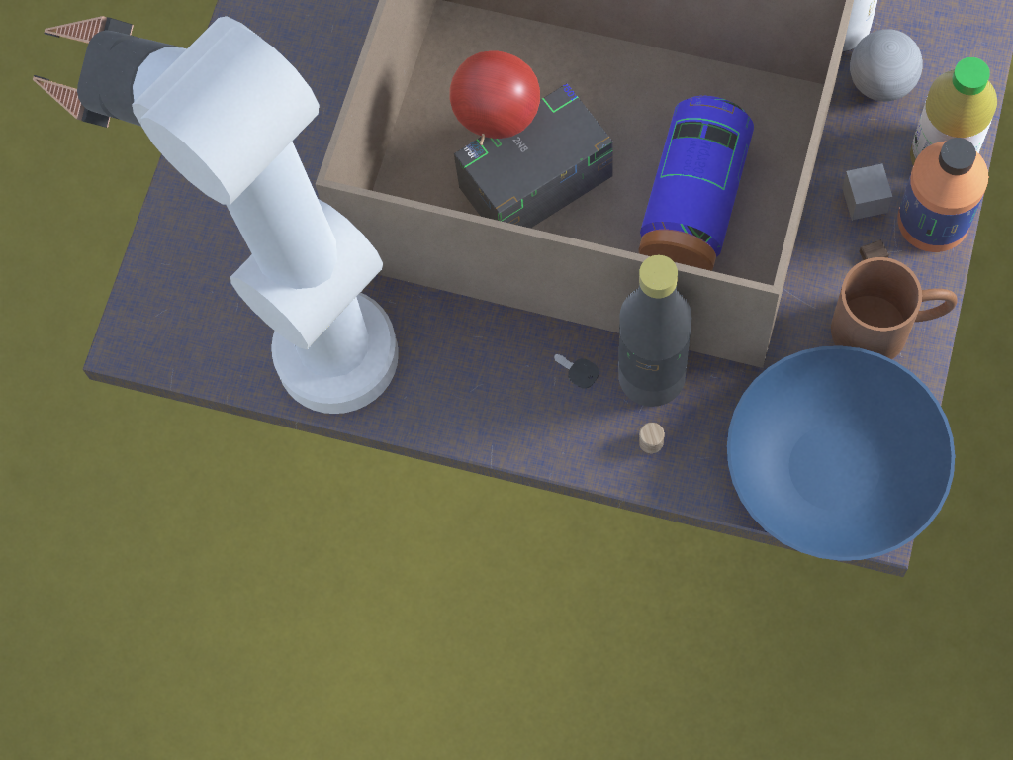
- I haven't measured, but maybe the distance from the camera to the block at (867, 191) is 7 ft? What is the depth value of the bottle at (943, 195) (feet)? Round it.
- ~5 ft
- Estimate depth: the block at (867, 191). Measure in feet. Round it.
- ~6 ft
